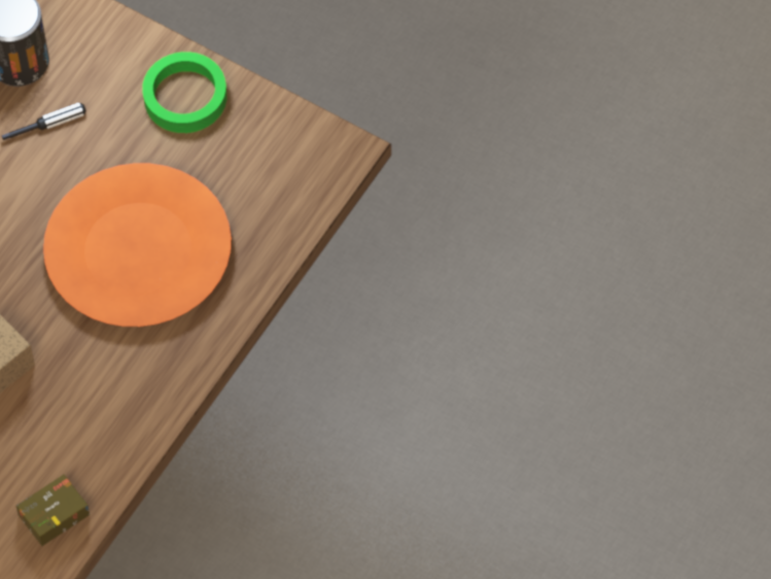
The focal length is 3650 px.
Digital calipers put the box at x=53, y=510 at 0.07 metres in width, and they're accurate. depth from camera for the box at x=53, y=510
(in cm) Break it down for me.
Real size = 7.0 cm (given)
Edges: (27, 527), (78, 493)
Size in the image = √((78 − 27)² + (527 − 493)²) = 61 px
Distance = focal length × real size / size in the image = 3650 × 7.0 / 61 = 418.9 cm
